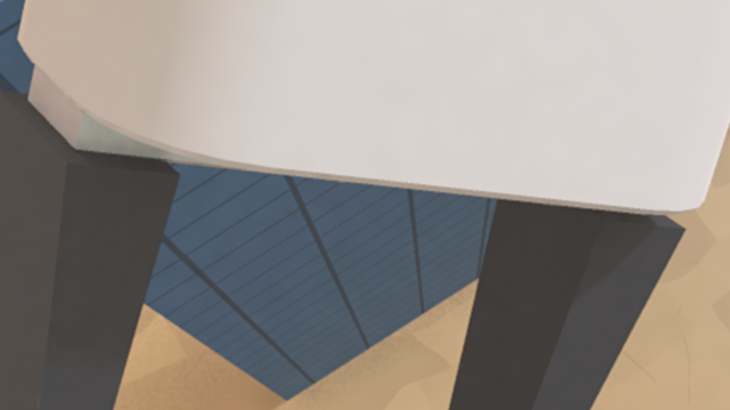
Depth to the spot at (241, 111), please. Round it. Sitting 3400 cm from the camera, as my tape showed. About 25 cm, going by the photo. Is 3400 cm a typo?
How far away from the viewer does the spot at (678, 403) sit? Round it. about 143 cm
